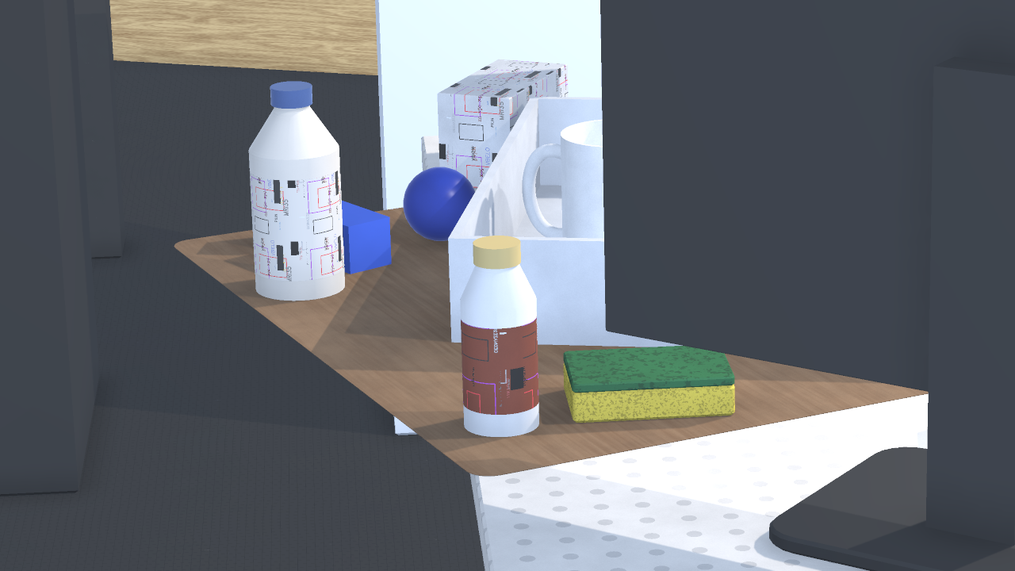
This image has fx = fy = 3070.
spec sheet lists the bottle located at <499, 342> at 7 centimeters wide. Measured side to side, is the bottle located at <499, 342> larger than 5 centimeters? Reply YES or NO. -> YES
